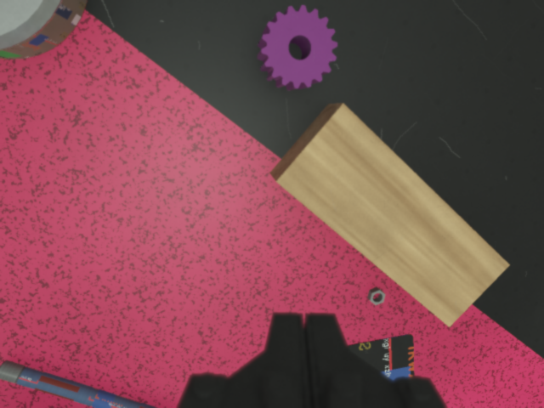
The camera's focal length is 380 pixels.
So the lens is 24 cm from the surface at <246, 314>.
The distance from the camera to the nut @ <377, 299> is 24.7 cm.
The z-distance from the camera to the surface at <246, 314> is 24 cm.
